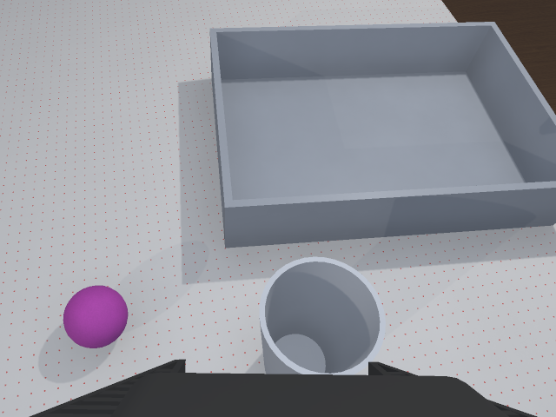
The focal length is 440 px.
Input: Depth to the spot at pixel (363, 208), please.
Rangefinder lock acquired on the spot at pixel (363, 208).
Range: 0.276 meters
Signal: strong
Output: 0.276 meters
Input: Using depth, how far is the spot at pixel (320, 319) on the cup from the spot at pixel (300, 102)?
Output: 0.199 meters
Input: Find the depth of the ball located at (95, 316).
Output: 0.228 meters
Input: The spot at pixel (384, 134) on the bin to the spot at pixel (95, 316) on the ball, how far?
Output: 0.254 meters
